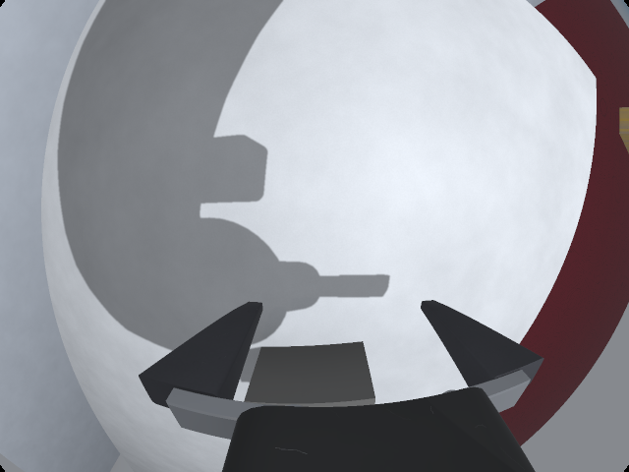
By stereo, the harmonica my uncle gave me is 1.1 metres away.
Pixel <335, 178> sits 0.127 metres from the camera.
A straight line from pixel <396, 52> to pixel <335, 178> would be 0.086 metres long.
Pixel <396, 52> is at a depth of 0.106 metres.
